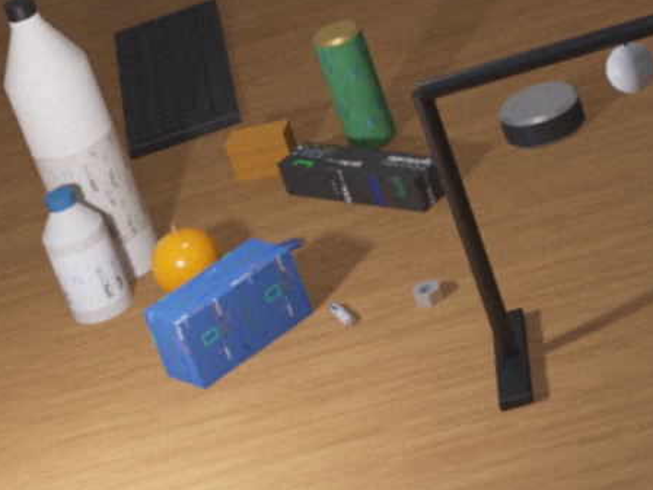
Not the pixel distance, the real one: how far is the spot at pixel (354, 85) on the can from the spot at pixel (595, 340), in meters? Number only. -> 0.56
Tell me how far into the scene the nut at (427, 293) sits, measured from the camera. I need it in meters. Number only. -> 3
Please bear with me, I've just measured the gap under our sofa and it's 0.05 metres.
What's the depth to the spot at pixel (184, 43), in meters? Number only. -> 3.74
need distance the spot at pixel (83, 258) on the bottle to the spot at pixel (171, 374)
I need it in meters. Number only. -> 0.19
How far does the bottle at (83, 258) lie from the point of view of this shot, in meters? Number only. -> 3.17
